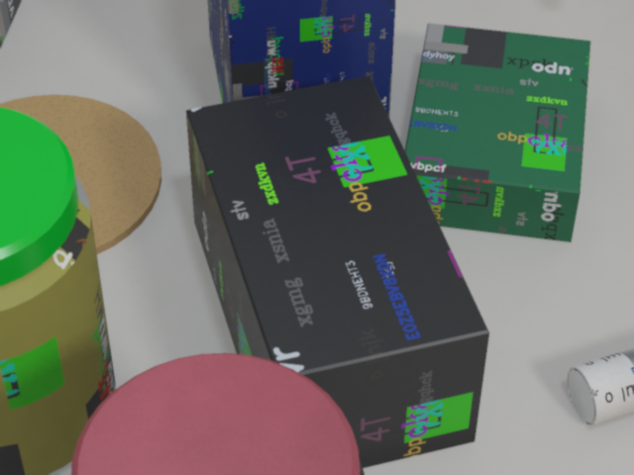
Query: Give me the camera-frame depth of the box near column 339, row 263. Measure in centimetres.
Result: Close to 52 centimeters.
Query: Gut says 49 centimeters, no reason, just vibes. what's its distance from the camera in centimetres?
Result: Its depth is about 52 centimeters.
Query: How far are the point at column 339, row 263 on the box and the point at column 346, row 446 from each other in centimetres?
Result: Straight line: 11.4 centimeters.
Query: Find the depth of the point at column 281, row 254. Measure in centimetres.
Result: It's about 52.2 centimeters away.
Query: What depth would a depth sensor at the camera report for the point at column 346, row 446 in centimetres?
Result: I'd say 41.6 centimeters.
